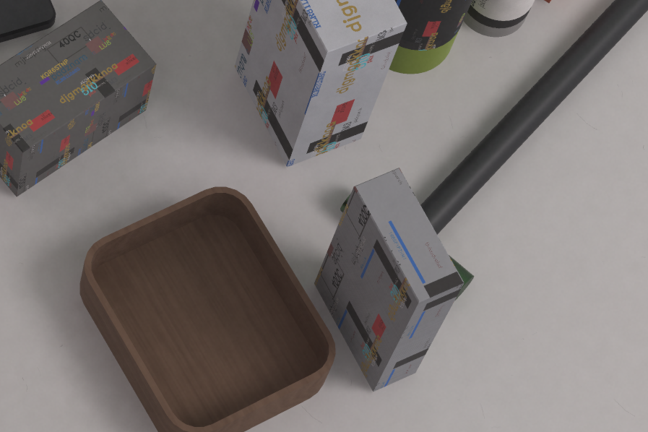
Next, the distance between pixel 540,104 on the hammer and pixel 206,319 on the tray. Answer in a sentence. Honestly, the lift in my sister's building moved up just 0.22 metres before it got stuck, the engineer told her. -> The straight-line distance between pixel 540,104 on the hammer and pixel 206,319 on the tray is 0.32 metres.
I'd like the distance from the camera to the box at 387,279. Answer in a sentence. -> The box at 387,279 has a depth from the camera of 1.85 metres.
